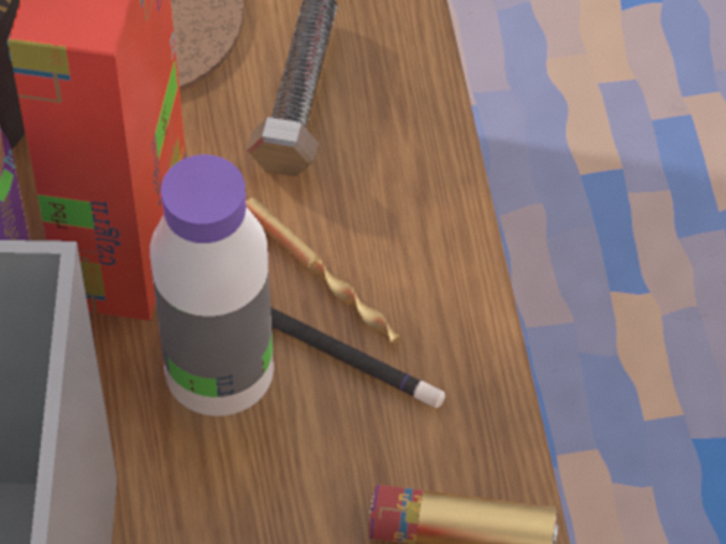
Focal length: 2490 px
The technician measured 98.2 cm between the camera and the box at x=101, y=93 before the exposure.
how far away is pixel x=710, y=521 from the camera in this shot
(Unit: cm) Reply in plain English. Depth: 184.8 cm.
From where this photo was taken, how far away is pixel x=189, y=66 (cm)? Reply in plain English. That's 119.9 cm.
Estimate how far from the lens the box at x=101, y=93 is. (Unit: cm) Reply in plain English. It's 98.2 cm away.
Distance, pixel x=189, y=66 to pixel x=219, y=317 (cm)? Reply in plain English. It comes to 20.6 cm.
